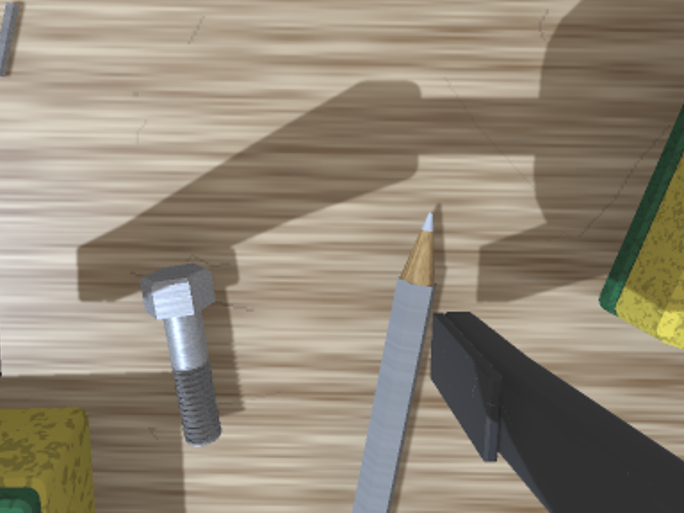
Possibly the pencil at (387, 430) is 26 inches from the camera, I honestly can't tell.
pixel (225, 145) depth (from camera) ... 5.4 inches
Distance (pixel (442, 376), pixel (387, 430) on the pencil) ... 1.5 inches
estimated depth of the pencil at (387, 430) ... 5.9 inches
